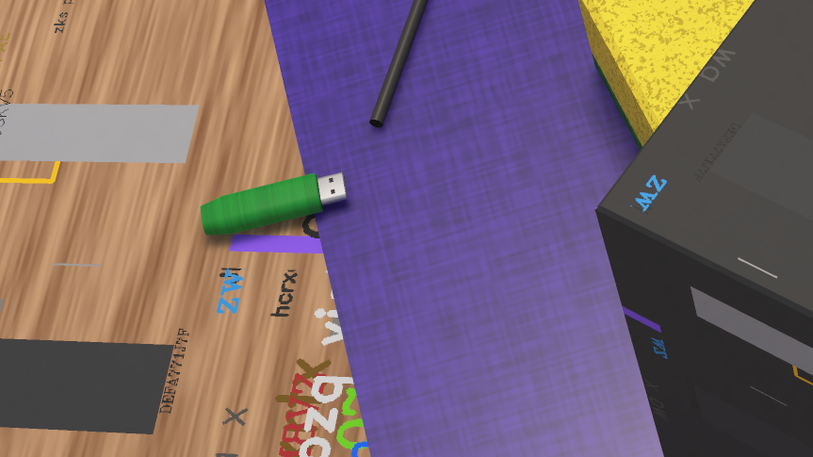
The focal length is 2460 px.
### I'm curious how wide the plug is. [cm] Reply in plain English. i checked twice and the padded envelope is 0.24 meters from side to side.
Looks like 1 cm.

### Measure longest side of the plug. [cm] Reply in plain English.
I'd say 3.8 cm.

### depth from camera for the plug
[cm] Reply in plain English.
About 63.2 cm.

